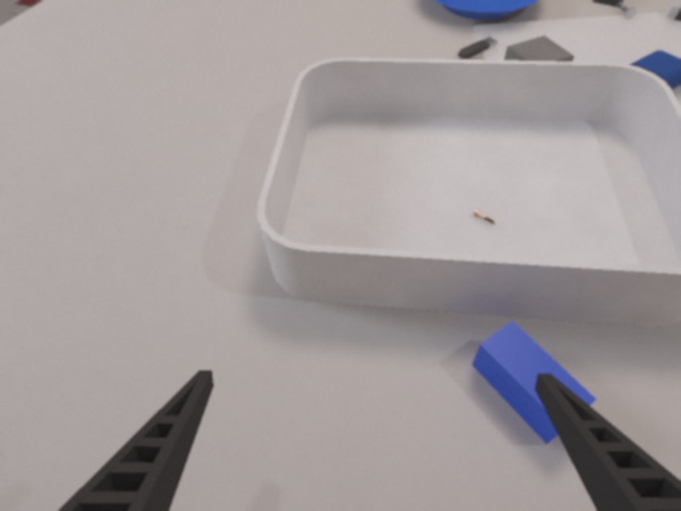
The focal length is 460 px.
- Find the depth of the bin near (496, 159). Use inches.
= 15.1
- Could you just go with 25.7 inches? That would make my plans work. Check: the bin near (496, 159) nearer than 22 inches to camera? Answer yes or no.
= Yes.
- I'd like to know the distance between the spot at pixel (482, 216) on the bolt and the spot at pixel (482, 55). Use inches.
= 9.4
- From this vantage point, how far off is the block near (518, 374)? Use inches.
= 9.6
